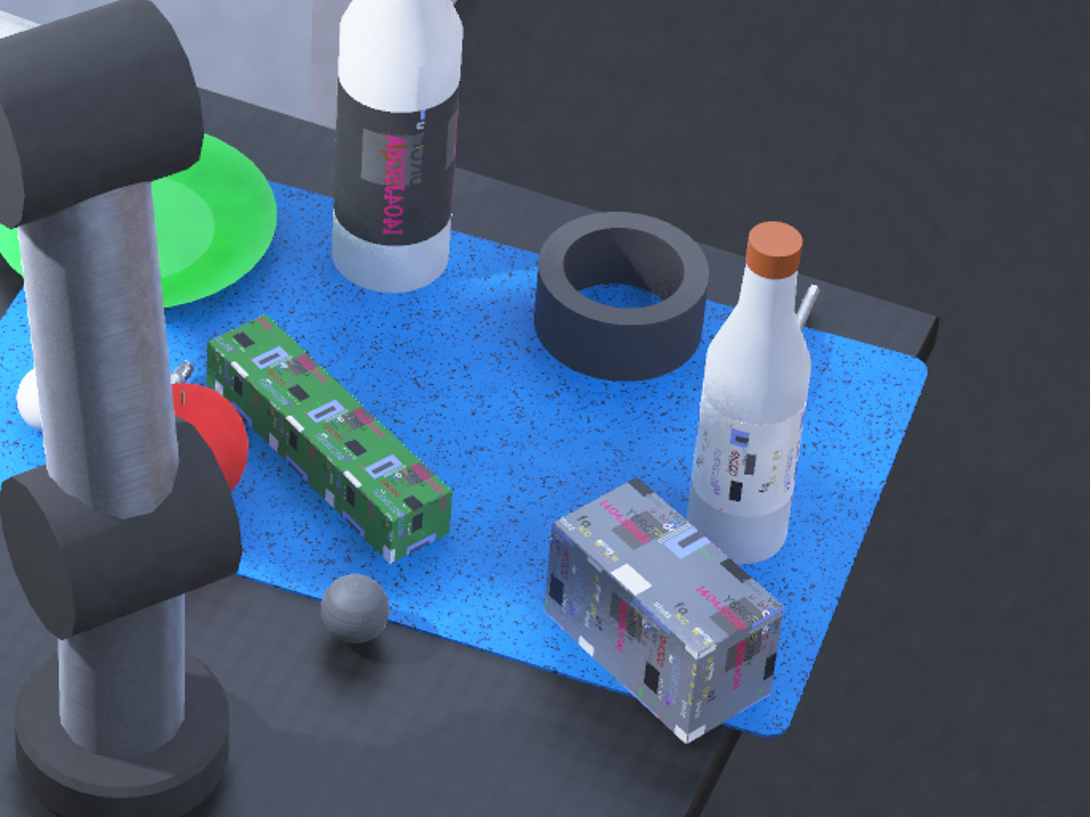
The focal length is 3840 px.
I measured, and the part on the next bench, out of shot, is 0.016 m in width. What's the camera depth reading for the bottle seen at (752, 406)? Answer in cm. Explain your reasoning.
True size ≈ 5.9 cm
Edges: (703, 385), (805, 398)
Size in pixels = √((805 - 703)² + (398 - 385)²) = 103 px
Depth = focal length · true size / size in pixels = 3840 · 5.9 / 103 = 220.0 cm
